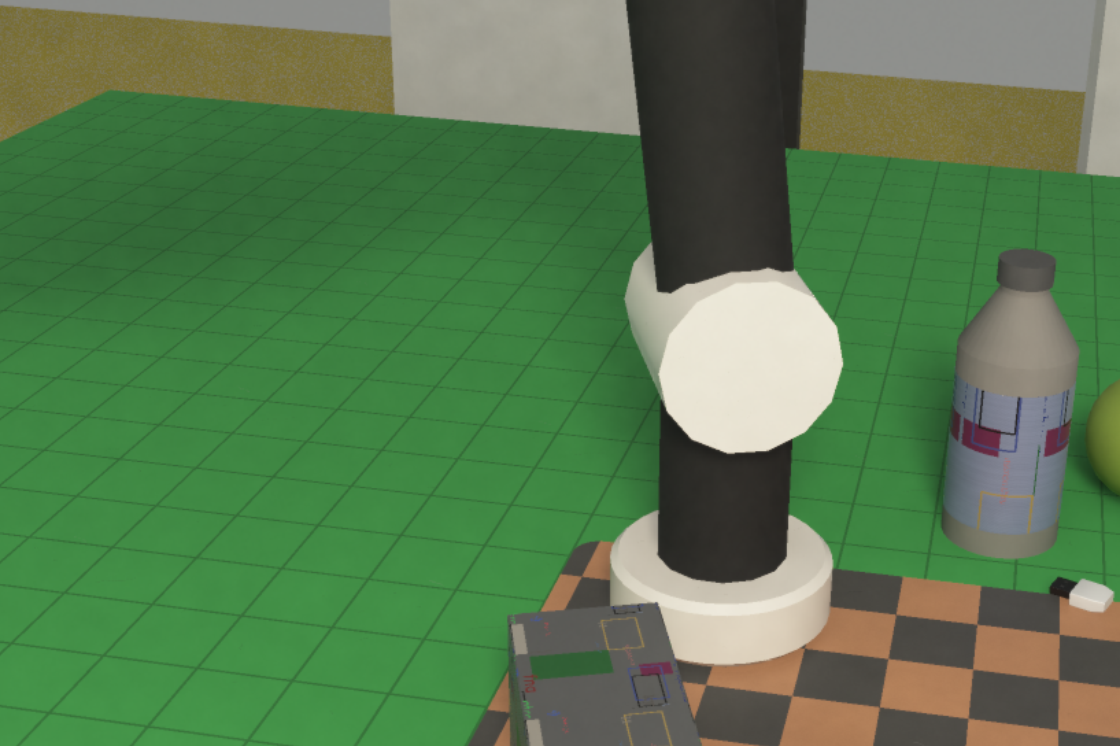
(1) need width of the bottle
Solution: About 2.5 in
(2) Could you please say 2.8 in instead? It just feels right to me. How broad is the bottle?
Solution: About 2.5 in
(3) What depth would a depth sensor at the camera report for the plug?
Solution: About 35 in
